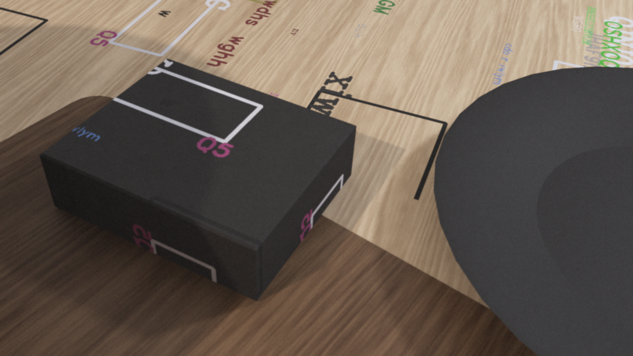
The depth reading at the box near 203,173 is 9.1 inches.
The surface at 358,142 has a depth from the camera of 11.5 inches.
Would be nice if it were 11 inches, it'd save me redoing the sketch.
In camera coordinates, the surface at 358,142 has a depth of 11.5 inches.
